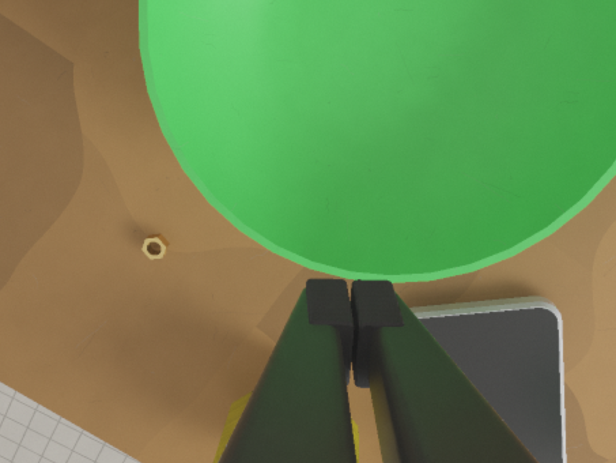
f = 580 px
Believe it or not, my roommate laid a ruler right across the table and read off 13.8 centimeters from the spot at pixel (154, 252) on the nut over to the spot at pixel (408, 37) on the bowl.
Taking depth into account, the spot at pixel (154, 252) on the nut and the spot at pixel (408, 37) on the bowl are 13.8 centimeters apart.
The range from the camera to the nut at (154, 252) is 25.2 centimeters.
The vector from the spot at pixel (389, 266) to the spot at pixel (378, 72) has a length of 7.2 centimeters.
